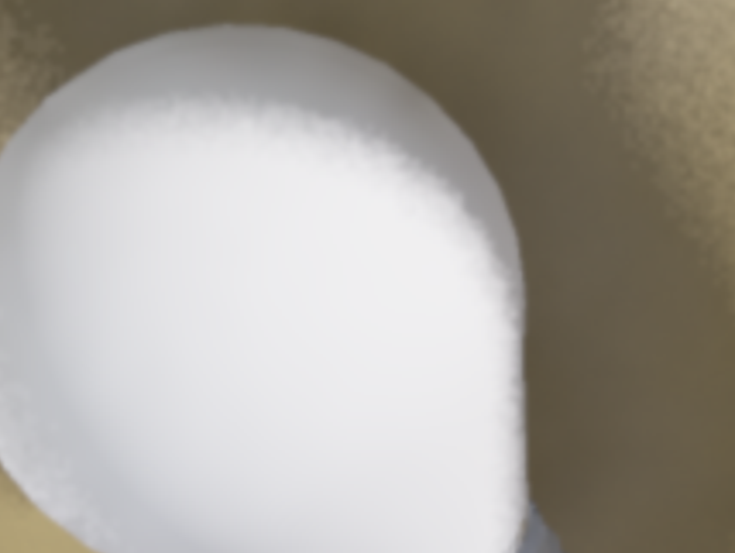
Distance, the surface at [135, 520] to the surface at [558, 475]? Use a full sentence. The 3D distance between the surface at [135, 520] and the surface at [558, 475] comes to 7 cm.
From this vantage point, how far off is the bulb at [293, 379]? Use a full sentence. Relative to the camera, the bulb at [293, 379] sits at a depth of 8.7 cm.
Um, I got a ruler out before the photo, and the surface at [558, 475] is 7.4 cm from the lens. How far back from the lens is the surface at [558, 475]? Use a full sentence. In camera coordinates, the surface at [558, 475] has a depth of 7.4 cm.
